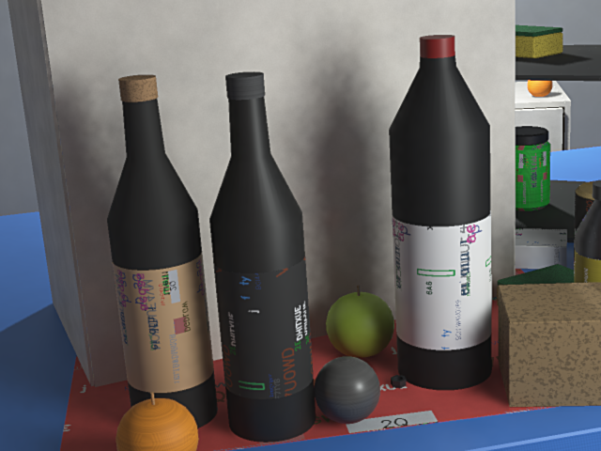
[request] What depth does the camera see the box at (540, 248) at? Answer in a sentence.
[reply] The distance from the camera to the box at (540, 248) is 1154 millimetres.
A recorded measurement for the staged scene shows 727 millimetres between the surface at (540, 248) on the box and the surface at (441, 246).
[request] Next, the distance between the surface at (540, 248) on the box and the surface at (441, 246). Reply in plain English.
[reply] Straight-line distance, the surface at (540, 248) on the box to the surface at (441, 246): 727 millimetres.
